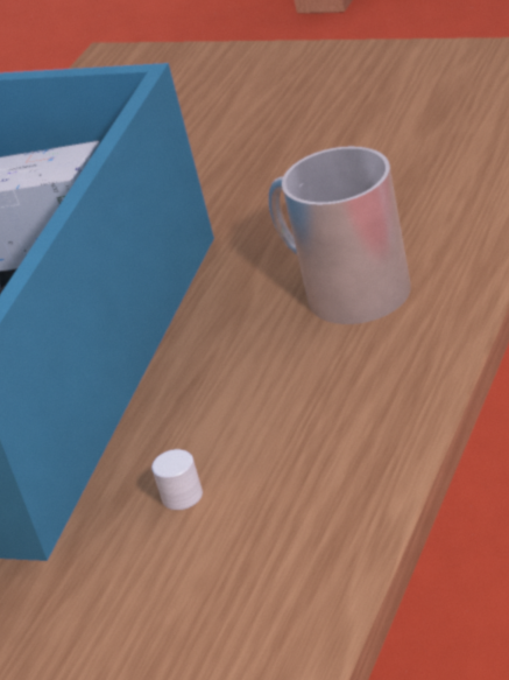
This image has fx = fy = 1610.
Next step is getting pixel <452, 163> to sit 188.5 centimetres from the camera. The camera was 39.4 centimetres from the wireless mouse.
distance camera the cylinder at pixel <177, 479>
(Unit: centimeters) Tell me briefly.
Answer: 111 centimetres.
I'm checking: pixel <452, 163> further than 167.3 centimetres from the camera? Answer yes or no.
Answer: No.
